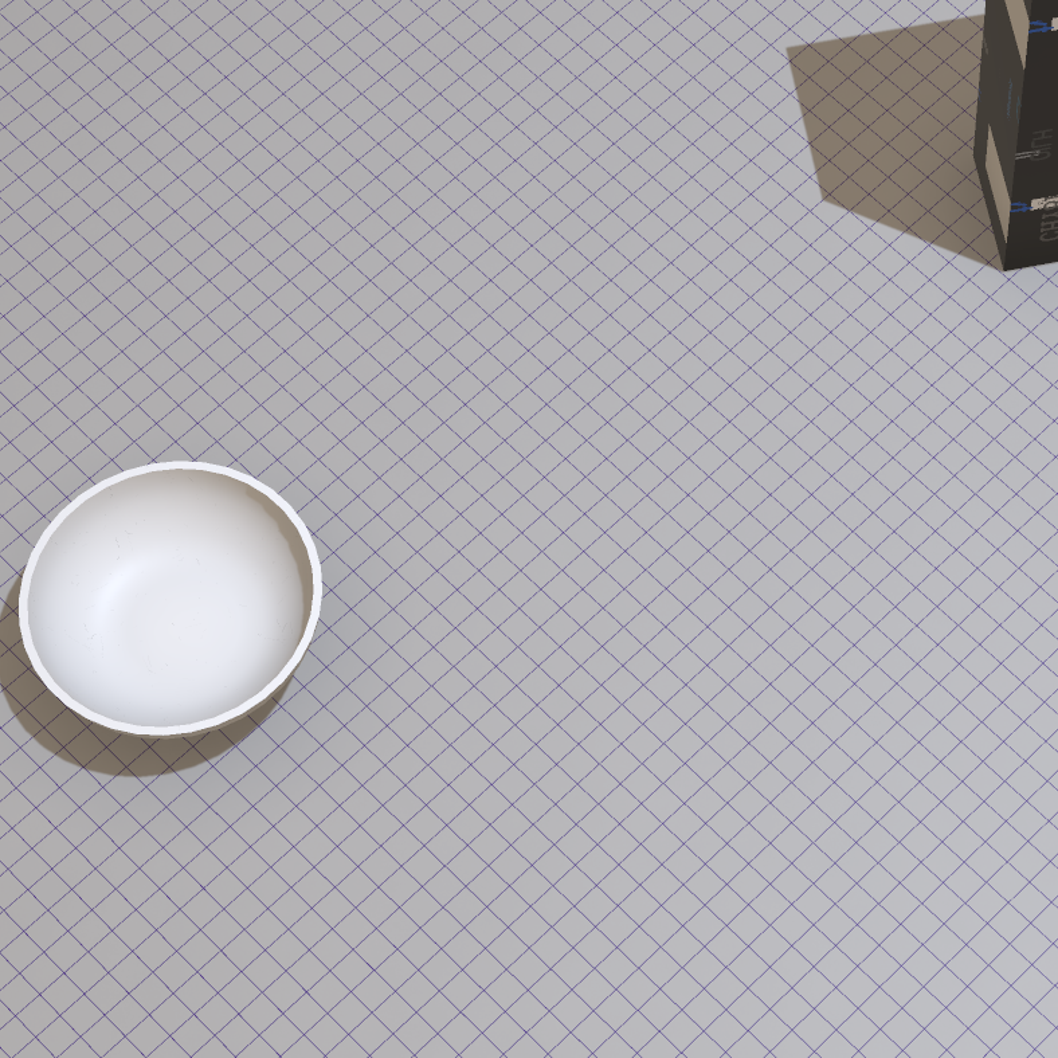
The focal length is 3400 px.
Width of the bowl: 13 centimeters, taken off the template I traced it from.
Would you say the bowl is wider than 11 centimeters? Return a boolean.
true

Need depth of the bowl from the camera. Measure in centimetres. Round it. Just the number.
153

